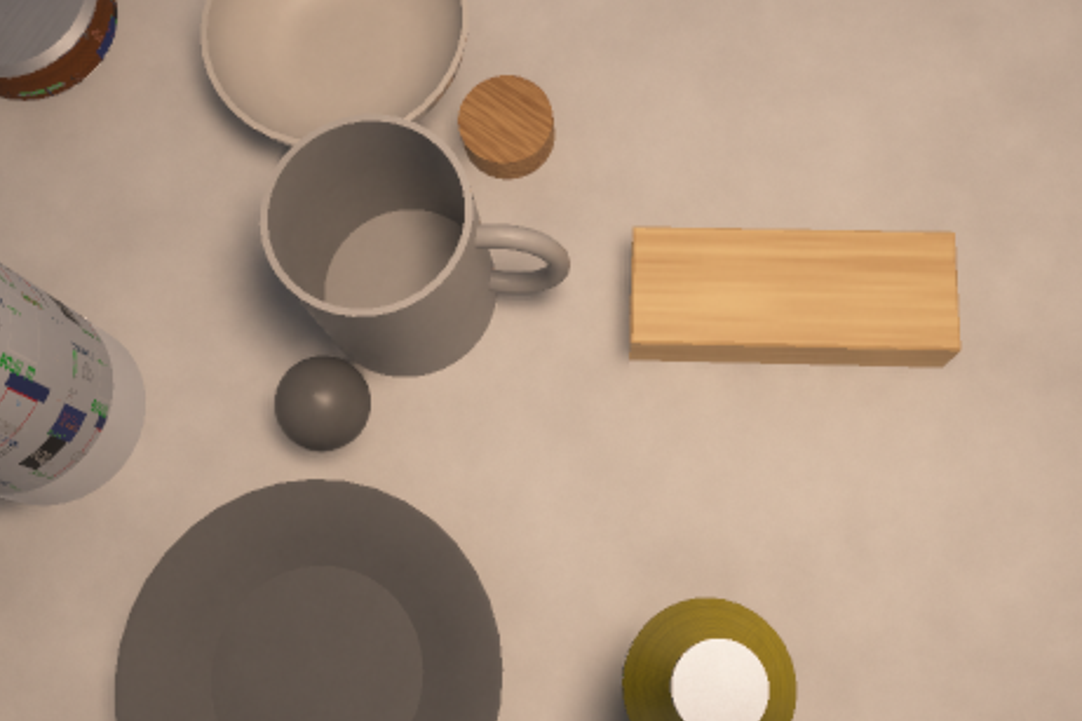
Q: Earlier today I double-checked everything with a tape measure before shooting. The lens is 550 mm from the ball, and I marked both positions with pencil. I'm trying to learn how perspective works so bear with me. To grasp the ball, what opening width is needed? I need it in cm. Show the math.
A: Depth = 55.0 cm (from the question)
Edges: (275, 402), (369, 402)
Size in pixels = 369 - 275 = 94 px
Focal length ~ 1260 px
Real size = depth * size in pixels / focal length = 55.0 * 94 / 1260 = 4.1 cm
